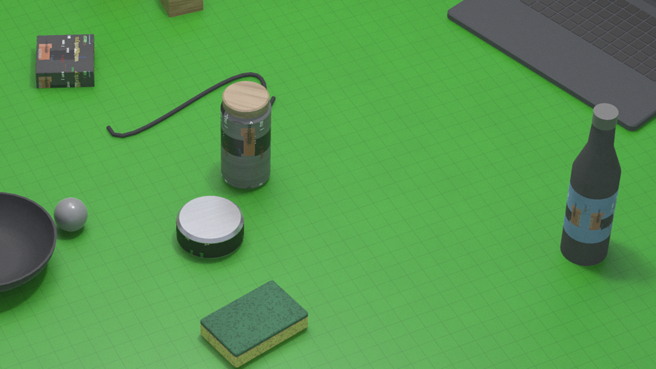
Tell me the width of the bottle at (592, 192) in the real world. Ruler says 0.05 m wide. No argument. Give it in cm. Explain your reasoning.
Real size ~ 5.0 cm (given)
Answer: 5.0 cm
